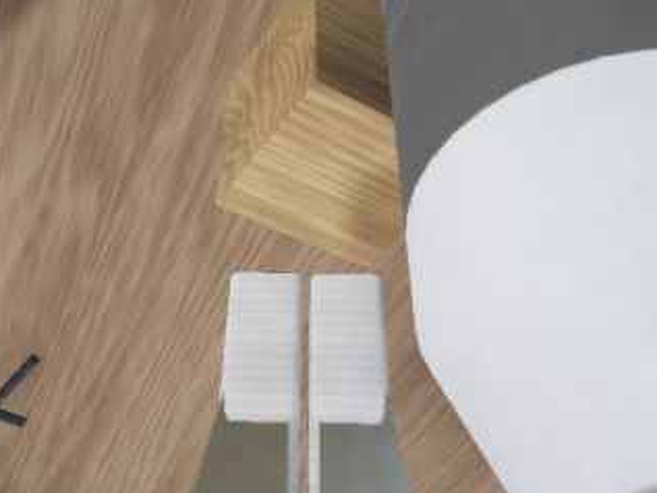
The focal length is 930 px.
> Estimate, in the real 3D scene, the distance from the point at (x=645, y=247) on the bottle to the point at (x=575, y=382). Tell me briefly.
It's about 12 mm.
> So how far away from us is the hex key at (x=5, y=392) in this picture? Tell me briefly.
About 259 mm from the camera.
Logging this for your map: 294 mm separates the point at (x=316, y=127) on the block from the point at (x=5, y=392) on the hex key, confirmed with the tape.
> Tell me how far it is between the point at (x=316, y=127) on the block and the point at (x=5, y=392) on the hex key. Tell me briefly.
Using the given value, 294 mm.
